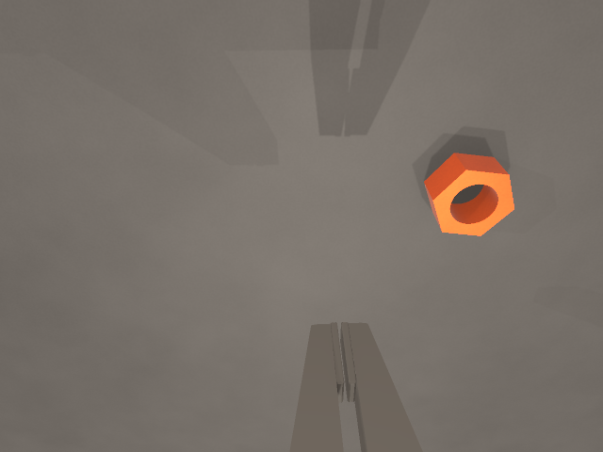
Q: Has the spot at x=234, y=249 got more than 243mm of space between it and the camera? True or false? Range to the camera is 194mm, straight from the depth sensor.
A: false
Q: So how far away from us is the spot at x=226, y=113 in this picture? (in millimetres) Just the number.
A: 156
